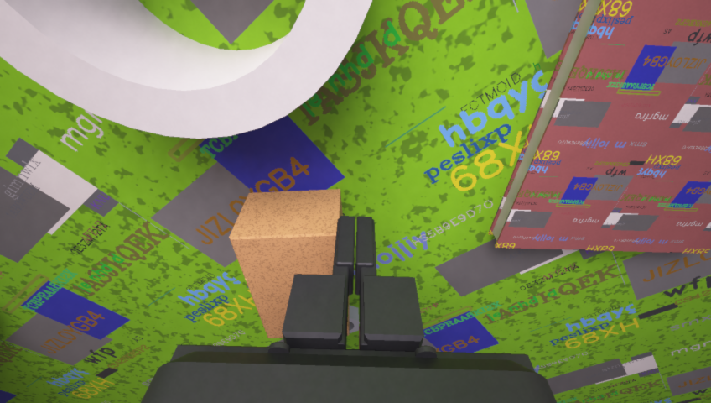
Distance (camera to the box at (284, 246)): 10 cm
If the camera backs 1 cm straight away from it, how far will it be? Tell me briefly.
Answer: That would be 11 cm.
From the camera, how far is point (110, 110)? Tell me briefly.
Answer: 6 cm from the camera.
